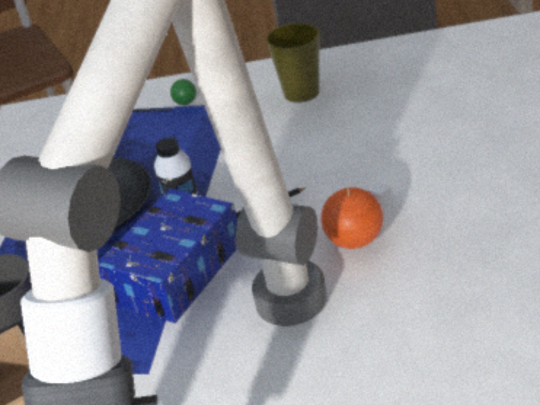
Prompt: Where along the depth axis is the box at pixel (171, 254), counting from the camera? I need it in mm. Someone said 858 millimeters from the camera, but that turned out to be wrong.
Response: 1093 millimeters

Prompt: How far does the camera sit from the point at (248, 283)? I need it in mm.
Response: 1131 millimeters

